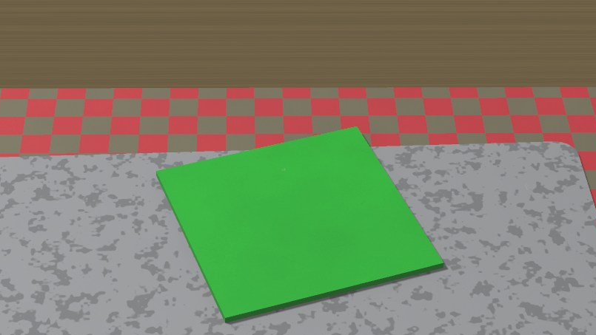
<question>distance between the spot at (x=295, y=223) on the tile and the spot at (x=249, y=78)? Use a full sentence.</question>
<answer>The distance from the spot at (x=295, y=223) on the tile to the spot at (x=249, y=78) is 52.8 centimeters.</answer>
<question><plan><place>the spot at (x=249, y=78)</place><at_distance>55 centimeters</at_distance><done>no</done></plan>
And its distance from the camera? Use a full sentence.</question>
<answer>The z-distance from the camera to the spot at (x=249, y=78) is 115.2 centimeters.</answer>
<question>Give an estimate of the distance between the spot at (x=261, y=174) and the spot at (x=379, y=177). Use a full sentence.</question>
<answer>Taking depth into account, the spot at (x=261, y=174) and the spot at (x=379, y=177) are 4.8 centimeters apart.</answer>
